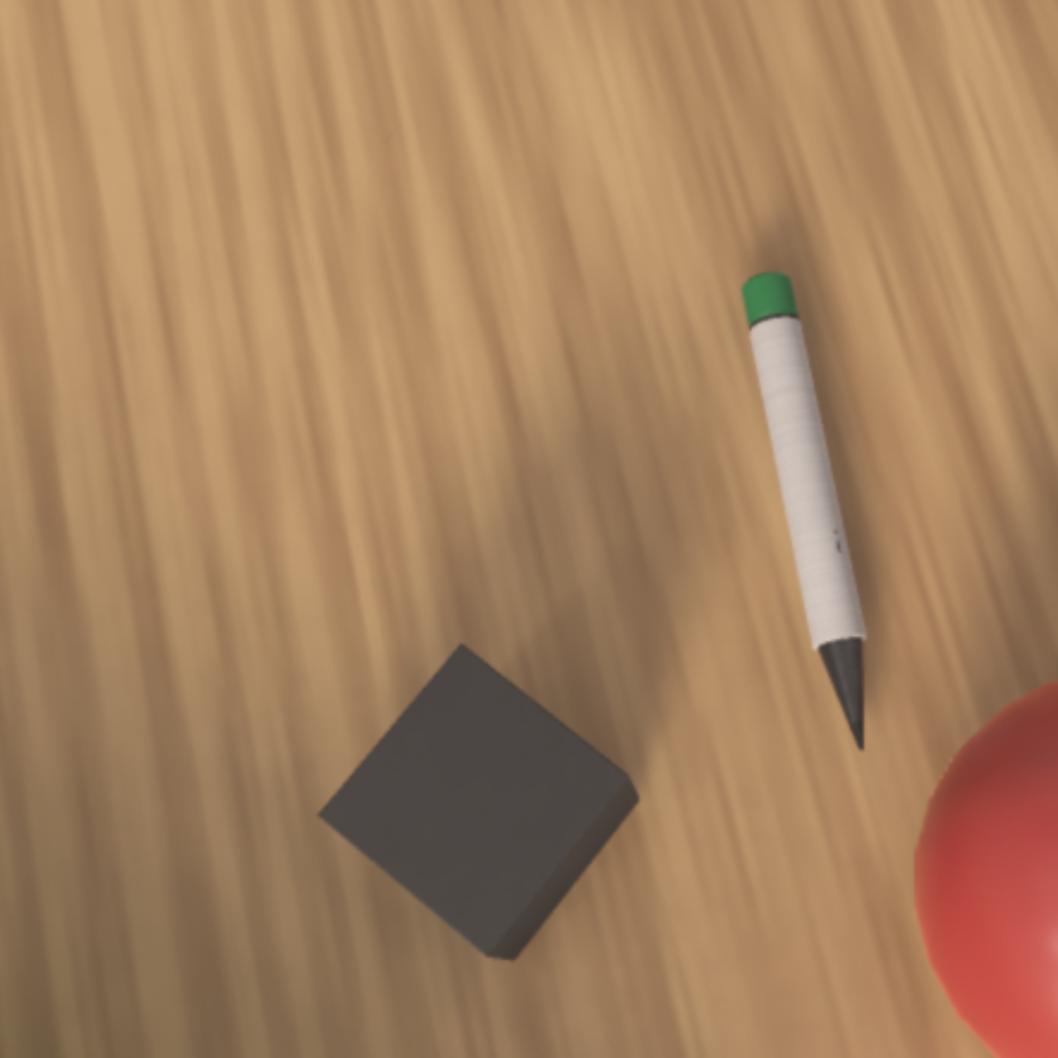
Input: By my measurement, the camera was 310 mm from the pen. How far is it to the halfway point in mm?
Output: 155 mm.
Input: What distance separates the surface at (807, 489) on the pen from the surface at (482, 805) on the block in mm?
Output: 86 mm.
